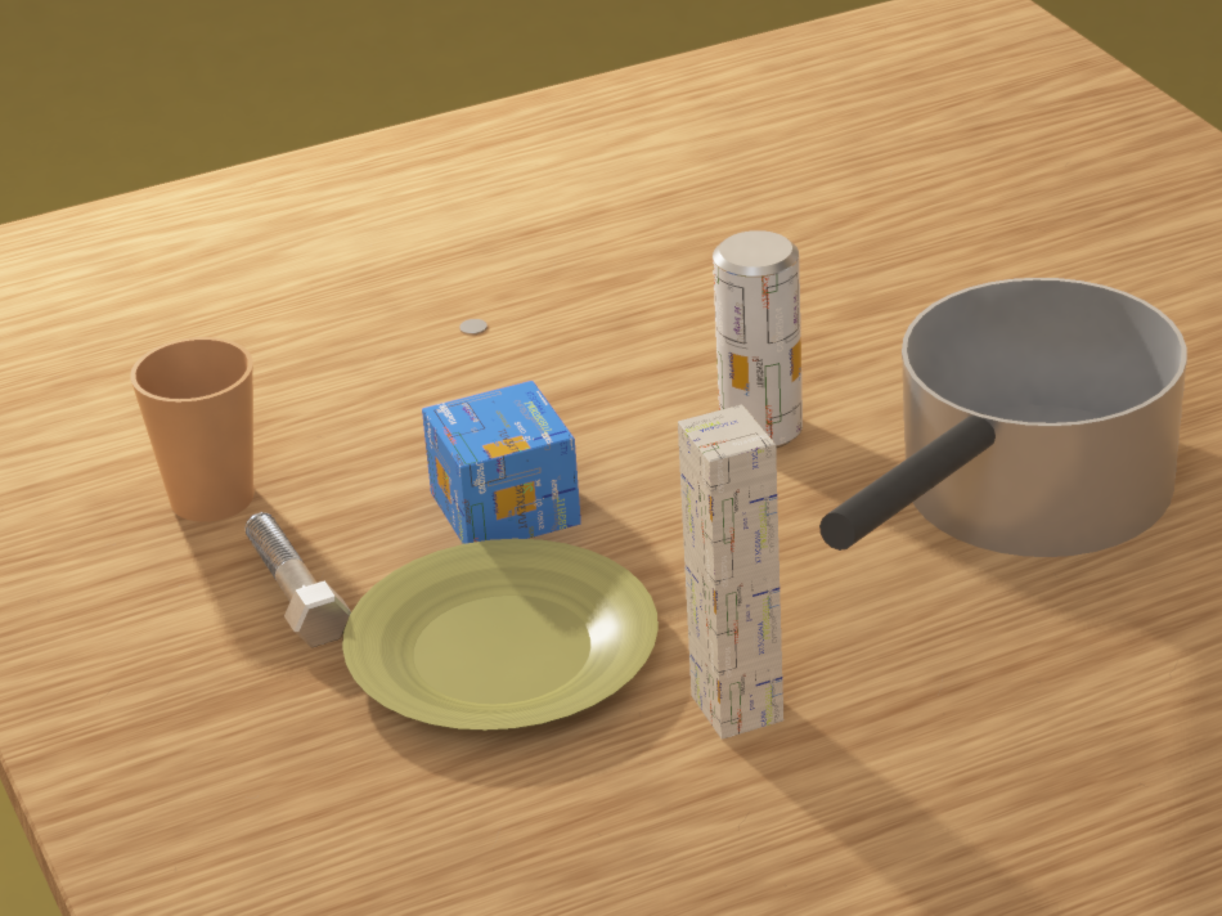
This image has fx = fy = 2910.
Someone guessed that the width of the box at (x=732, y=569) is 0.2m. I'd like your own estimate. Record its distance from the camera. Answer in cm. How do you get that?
True span ≈ 5.2 cm
Opposite edges: (686, 574), (779, 570)
Span in pixels = √((779 - 686)² + (574 - 570)²) = 93 px
Distance = focal length · true span / span in pixels = 2910 · 5.2 / 93 = 162.7 cm
